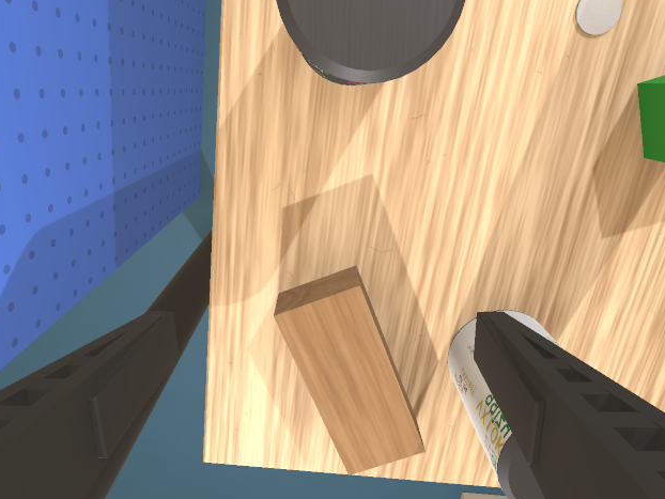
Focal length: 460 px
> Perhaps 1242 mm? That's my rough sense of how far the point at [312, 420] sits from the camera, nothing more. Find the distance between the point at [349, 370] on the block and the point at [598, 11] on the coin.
261 mm
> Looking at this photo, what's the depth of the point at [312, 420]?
357 mm
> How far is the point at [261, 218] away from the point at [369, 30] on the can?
168 mm
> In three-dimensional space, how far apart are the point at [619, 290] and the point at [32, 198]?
546 mm
